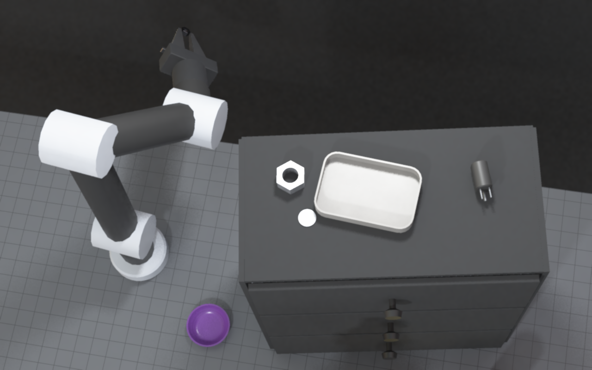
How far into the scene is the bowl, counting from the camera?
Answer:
2.03 m
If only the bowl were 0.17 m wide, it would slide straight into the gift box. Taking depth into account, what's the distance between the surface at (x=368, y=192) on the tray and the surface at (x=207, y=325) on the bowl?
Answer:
0.6 m
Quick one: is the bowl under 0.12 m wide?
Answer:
yes
